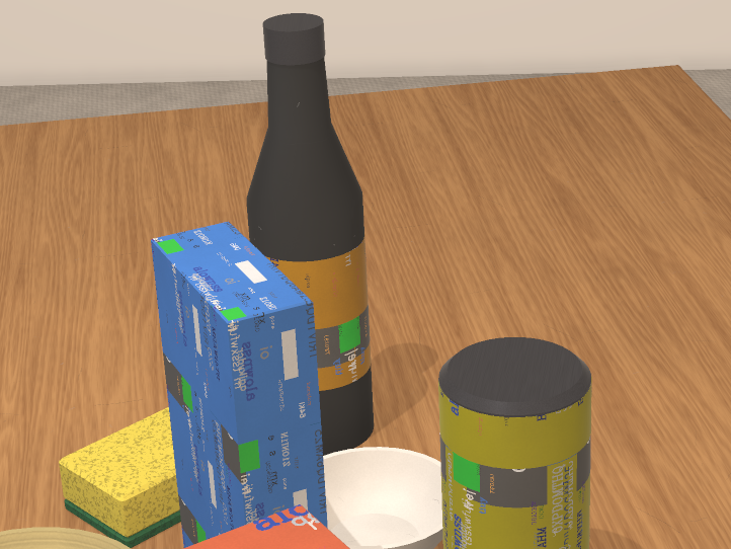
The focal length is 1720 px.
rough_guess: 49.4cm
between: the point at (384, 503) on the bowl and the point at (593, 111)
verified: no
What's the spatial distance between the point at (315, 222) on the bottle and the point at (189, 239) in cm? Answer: 12.9 cm
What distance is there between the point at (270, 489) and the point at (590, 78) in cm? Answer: 80.3 cm
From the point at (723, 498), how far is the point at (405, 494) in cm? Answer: 16 cm
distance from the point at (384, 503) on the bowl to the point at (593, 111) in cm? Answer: 58.5 cm
